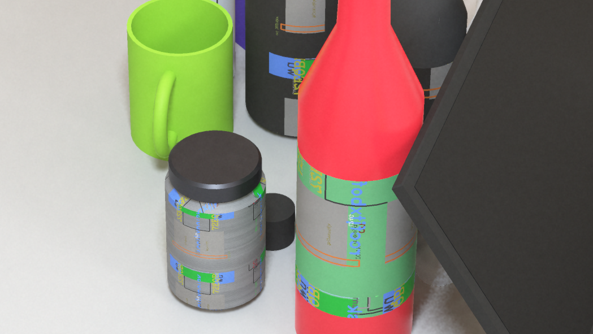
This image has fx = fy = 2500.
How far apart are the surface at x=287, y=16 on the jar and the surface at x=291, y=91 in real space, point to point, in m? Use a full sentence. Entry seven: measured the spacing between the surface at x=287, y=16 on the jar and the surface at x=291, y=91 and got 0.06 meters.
Measured point to point, the surface at x=287, y=16 on the jar and the surface at x=291, y=91 are 0.06 meters apart.
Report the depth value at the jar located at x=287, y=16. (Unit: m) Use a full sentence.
The distance between the lens and the jar located at x=287, y=16 is 1.6 meters.
